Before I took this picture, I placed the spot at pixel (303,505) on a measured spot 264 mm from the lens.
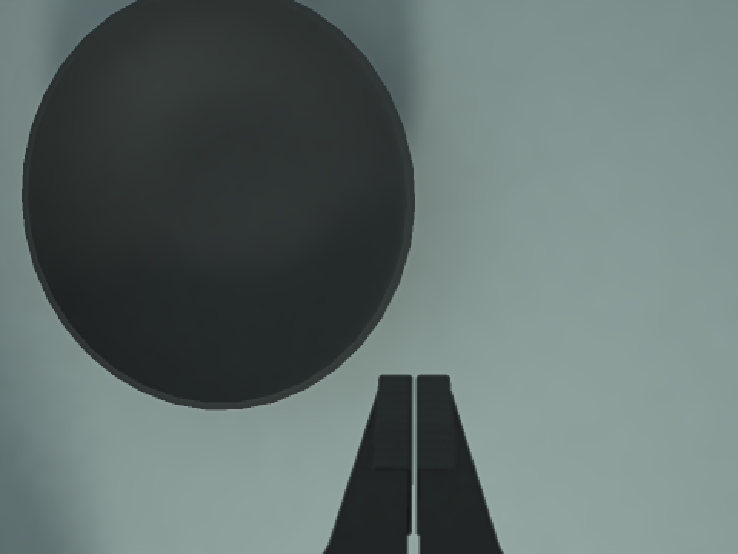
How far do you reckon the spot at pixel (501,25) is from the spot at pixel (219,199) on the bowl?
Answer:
118 mm.
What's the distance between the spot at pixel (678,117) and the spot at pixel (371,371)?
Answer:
136 mm.
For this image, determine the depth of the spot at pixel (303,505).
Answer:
264 mm.
